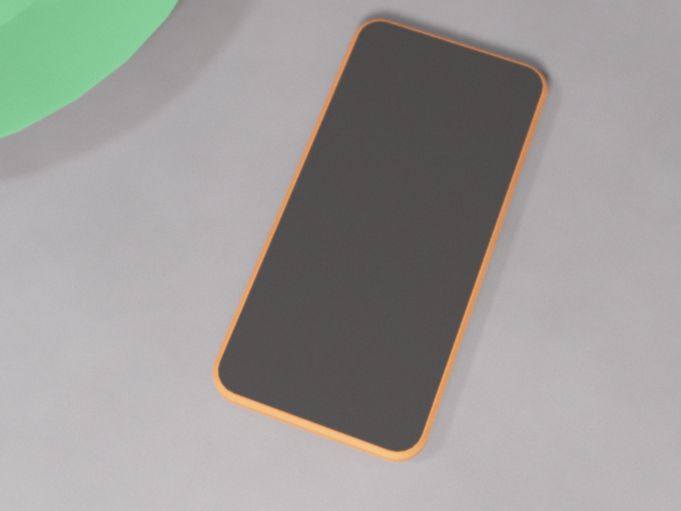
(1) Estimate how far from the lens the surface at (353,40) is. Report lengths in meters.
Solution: 0.434 metres
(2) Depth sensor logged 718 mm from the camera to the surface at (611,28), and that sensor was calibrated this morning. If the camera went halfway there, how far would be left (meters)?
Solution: 0.359 metres
